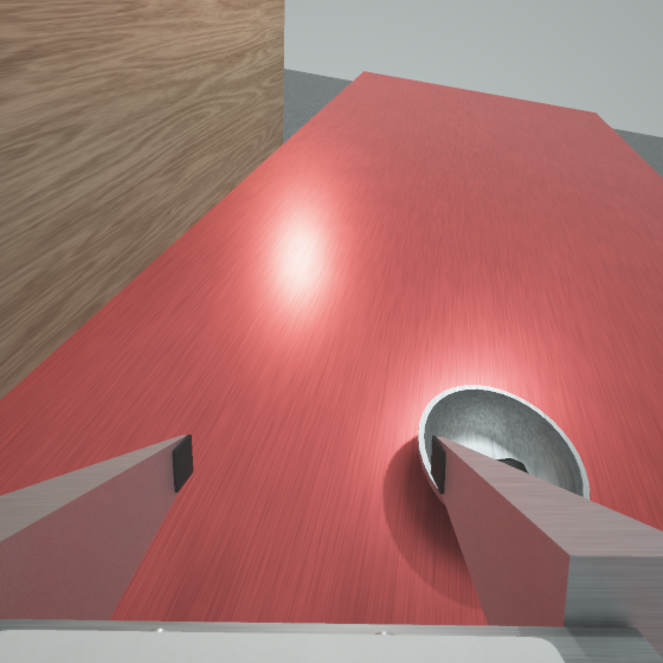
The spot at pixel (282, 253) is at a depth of 35.2 centimeters.
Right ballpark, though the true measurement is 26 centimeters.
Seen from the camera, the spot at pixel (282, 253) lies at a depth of 26 centimeters.
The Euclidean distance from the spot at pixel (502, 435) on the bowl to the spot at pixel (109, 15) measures 49 centimeters.
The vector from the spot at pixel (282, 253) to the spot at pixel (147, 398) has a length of 13.4 centimeters.
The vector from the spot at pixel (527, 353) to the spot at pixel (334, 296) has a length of 11.7 centimeters.
